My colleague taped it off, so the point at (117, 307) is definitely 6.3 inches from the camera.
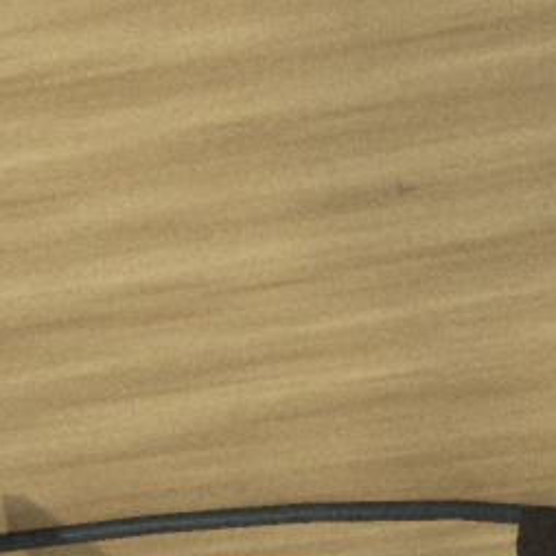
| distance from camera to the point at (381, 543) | 7 inches |
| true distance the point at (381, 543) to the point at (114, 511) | 2.3 inches |
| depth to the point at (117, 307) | 6.3 inches |
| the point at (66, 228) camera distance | 6.1 inches |
